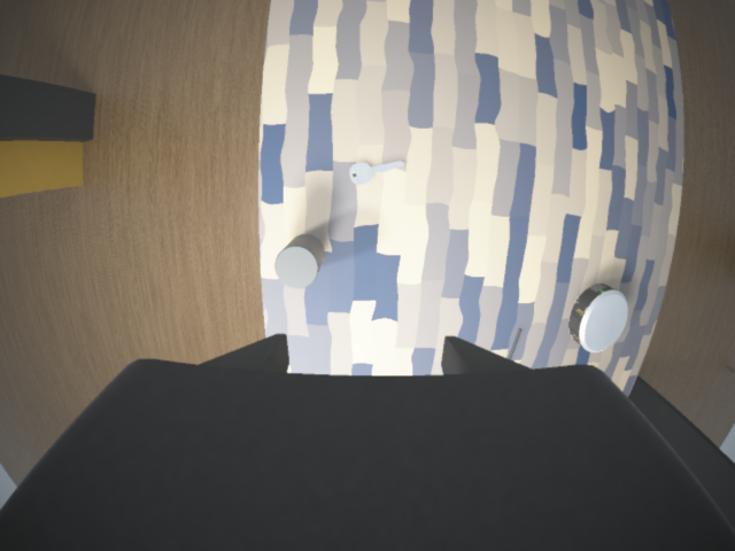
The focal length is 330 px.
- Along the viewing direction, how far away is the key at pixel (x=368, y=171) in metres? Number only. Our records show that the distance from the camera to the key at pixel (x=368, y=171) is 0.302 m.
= 0.302
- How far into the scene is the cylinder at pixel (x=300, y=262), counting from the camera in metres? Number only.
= 0.269
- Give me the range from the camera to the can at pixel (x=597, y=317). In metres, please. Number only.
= 0.324
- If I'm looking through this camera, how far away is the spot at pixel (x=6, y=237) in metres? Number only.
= 0.996
